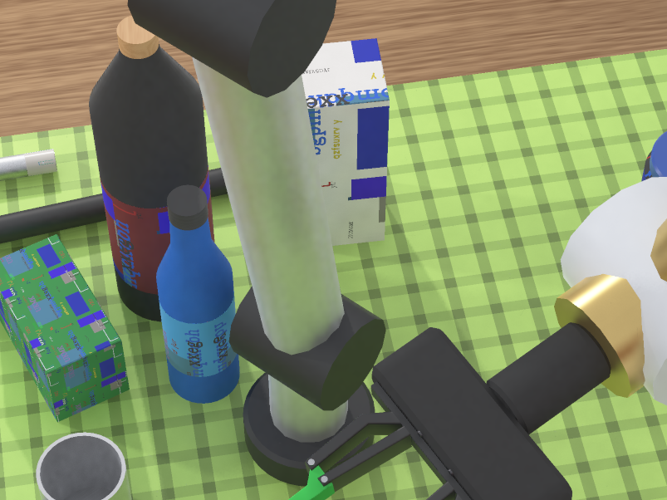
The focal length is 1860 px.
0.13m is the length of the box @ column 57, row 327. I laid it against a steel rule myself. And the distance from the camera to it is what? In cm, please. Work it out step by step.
Physical size = 13.0 cm (as stated)
Endpoints: (16, 251), (101, 402)
Size in the image = sqrt((101 - 16)^2 + (402 - 251)^2) = 173 px
Distance = focal length * physical size / size in the image = 1860 * 13.0 / 173 = 139.8 cm
